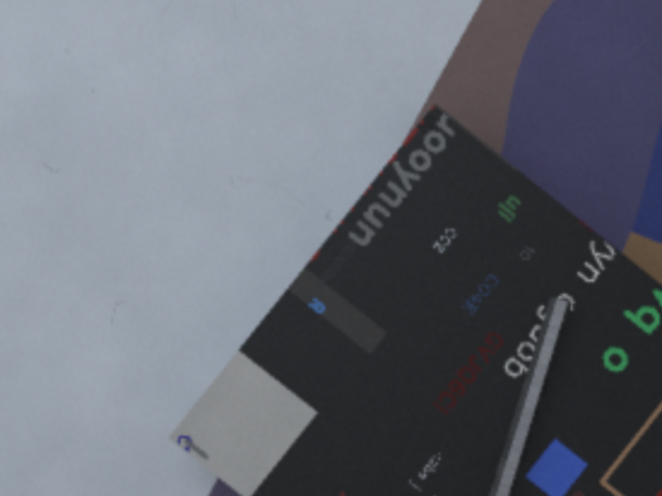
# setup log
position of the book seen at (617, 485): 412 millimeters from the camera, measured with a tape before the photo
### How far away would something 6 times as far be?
2472 millimeters

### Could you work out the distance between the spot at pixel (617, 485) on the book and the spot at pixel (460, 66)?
Around 155 millimeters

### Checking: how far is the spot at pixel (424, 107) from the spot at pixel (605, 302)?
Around 94 millimeters

